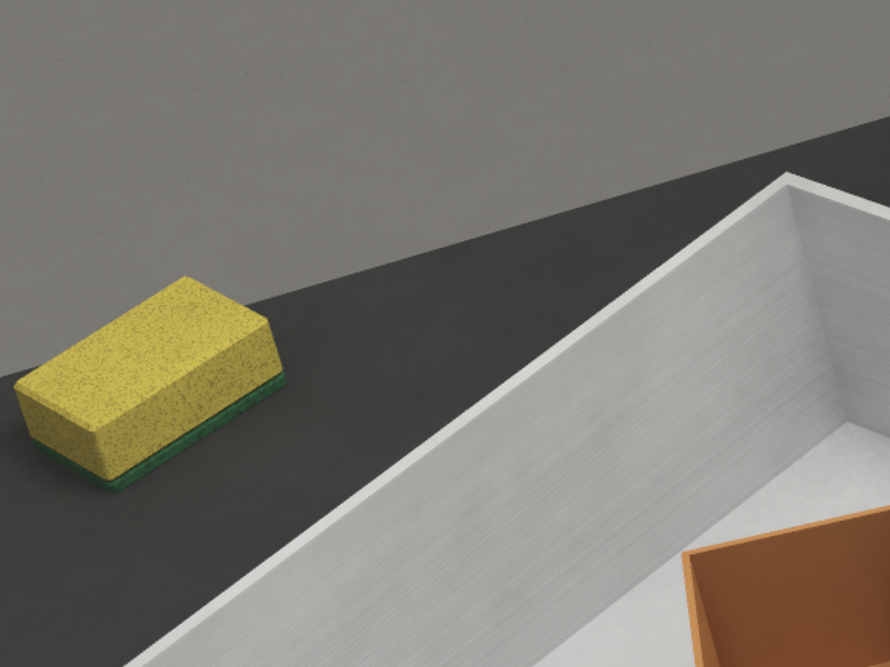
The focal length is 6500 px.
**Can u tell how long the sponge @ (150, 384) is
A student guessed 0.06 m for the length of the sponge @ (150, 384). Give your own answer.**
around 0.11 m

